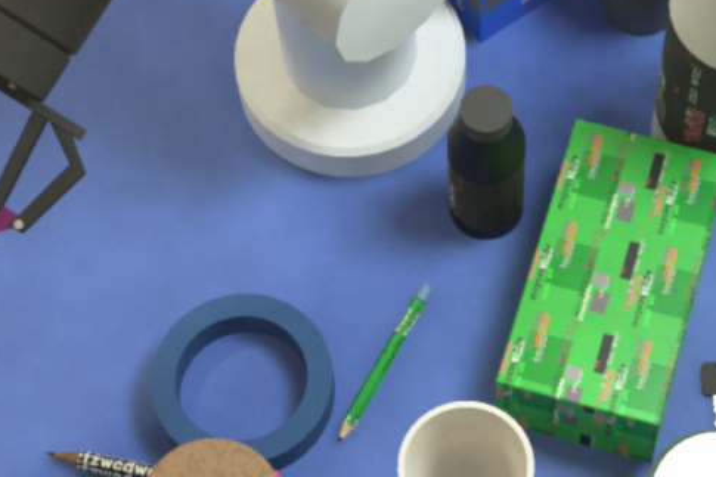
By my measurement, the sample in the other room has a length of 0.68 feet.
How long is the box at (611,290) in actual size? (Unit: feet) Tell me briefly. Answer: 0.6 feet or so.
